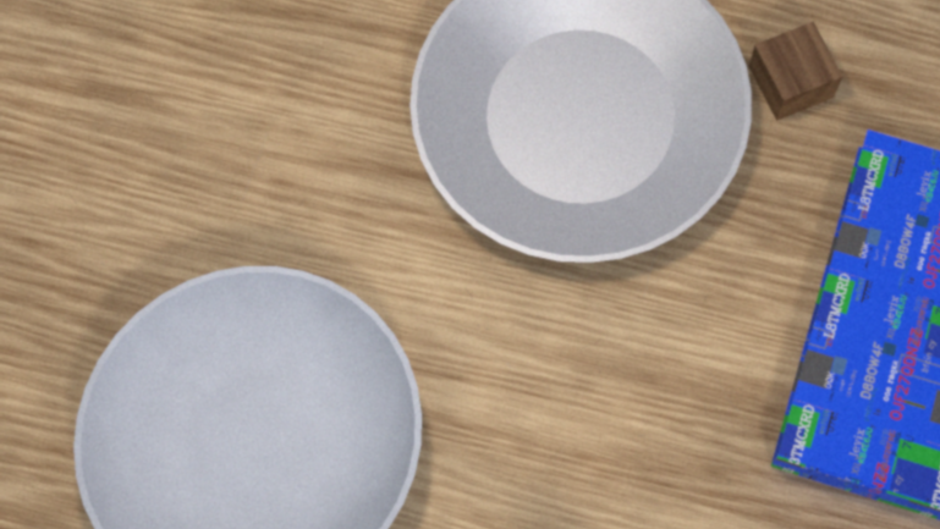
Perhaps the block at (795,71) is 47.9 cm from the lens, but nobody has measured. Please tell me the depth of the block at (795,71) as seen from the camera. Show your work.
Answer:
True size ≈ 3.8 cm
Edge pixels: (760, 87), (829, 53)
Size in the image = √((829 − 760)² + (87 − 53)²) = 77 px
Focal length ≈ 1520 px
Depth = focal length × true size ÷ size in the image = 1520 × 3.8 ÷ 77 = 75.0 cm
